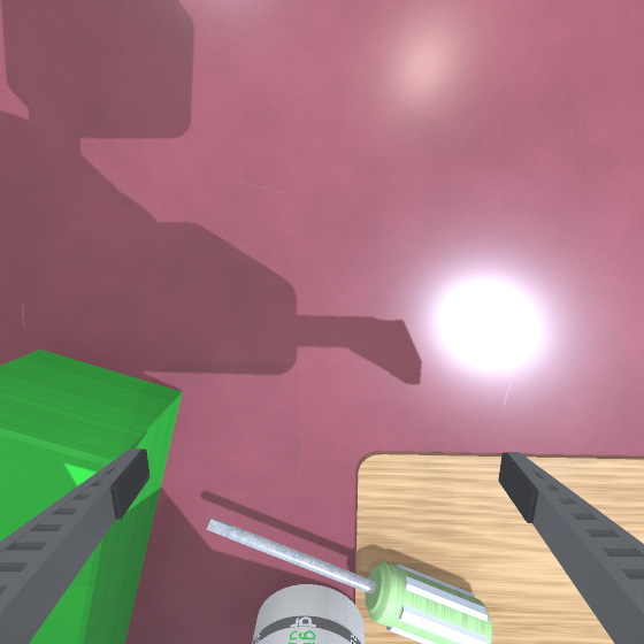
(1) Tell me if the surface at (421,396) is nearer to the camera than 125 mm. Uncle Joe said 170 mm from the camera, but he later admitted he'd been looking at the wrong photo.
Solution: no
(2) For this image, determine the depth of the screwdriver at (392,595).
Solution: ~153 mm
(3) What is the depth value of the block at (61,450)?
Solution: ~108 mm
